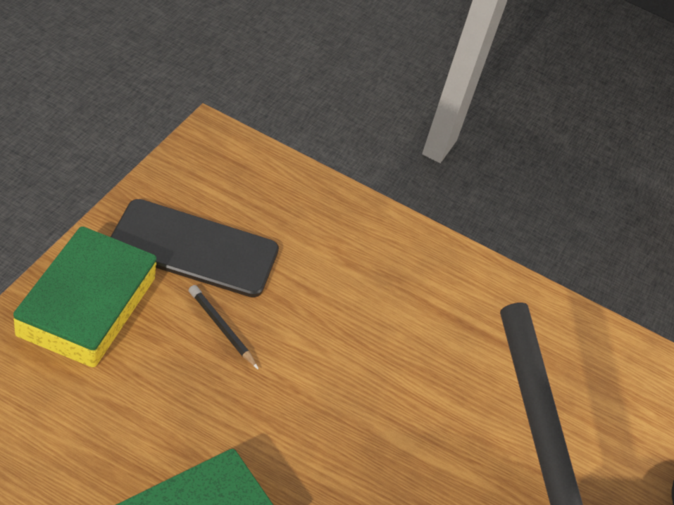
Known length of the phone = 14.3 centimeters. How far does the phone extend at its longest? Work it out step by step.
Real size: about 14.3 cm (your figure)
There's nothing to calculate: the length is 14.3 cm.
